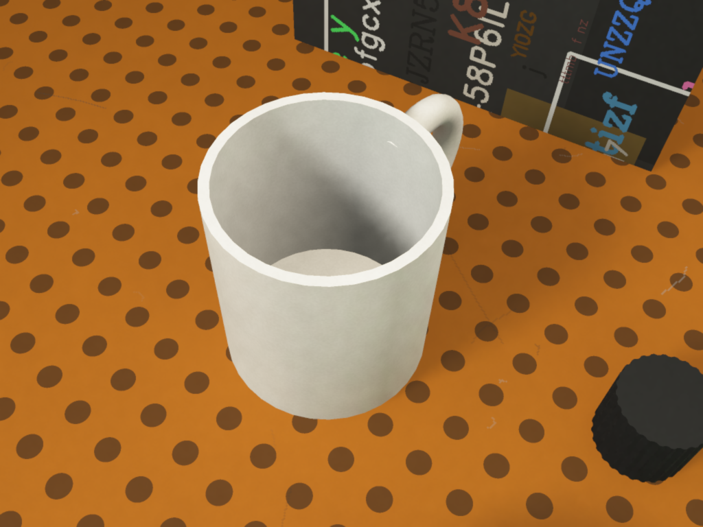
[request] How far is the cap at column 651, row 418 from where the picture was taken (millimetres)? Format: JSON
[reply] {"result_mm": 227}
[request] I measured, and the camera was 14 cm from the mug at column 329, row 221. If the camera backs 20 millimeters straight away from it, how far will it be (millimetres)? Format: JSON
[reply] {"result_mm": 160}
